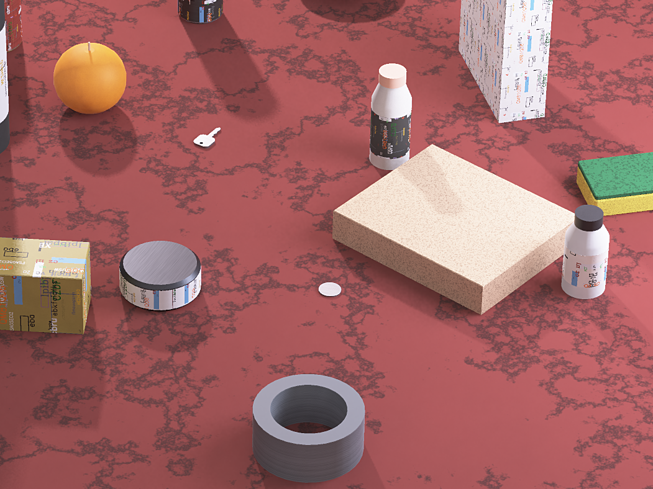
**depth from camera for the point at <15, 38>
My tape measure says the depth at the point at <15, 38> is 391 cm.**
391 cm

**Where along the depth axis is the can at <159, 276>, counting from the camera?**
352 cm

